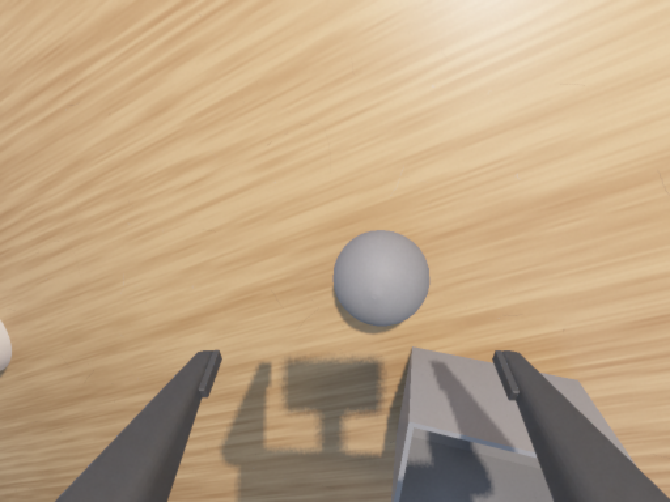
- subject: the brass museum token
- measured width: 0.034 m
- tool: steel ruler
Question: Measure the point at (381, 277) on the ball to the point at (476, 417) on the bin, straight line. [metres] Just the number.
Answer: 0.092

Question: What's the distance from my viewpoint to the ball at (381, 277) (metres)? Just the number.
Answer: 0.177

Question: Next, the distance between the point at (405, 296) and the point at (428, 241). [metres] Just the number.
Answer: 0.056

